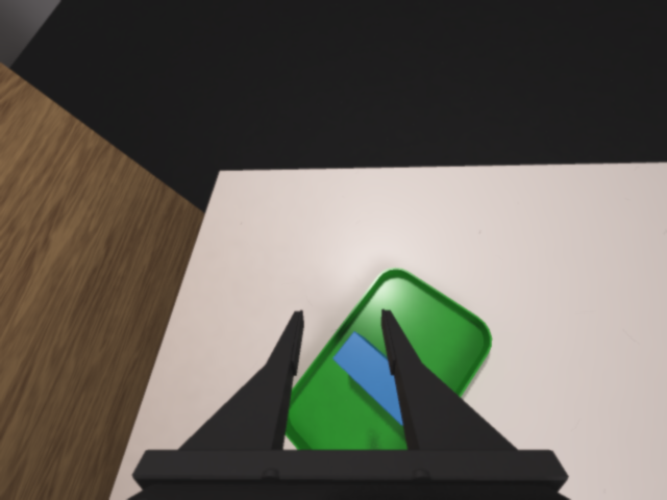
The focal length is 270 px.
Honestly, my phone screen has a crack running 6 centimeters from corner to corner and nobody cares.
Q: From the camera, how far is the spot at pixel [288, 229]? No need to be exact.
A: Around 42 centimeters
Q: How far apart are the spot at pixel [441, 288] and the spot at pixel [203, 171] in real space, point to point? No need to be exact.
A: Around 189 centimeters
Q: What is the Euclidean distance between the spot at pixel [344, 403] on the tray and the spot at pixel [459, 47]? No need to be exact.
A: Around 219 centimeters
